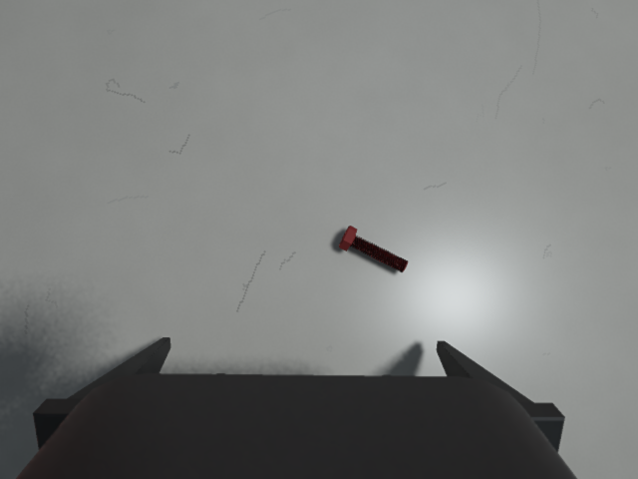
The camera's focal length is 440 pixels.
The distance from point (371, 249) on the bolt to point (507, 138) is 7.3 centimetres.
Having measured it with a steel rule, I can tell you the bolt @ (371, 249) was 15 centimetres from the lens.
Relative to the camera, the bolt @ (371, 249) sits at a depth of 15 centimetres.
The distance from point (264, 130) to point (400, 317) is 8.3 centimetres.
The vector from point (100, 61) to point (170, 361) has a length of 11.1 centimetres.
